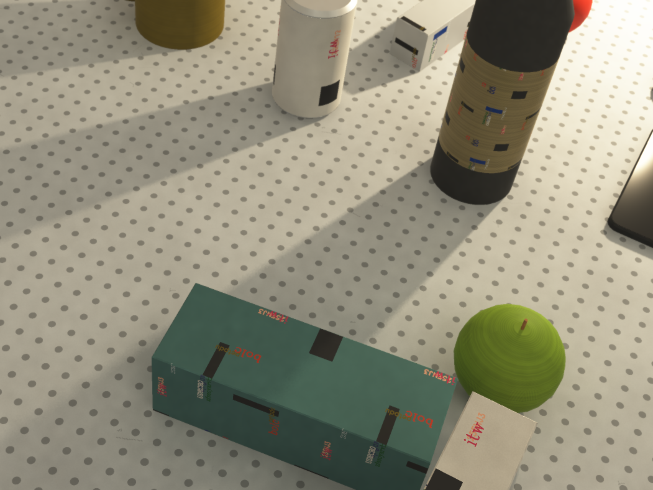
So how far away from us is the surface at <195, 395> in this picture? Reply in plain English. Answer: In camera coordinates, the surface at <195, 395> has a depth of 26.8 inches.
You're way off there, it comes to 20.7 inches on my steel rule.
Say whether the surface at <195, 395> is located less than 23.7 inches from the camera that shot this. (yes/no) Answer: yes
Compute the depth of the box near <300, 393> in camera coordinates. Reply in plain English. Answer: Relative to the camera, the box near <300, 393> sits at a depth of 20.1 inches.
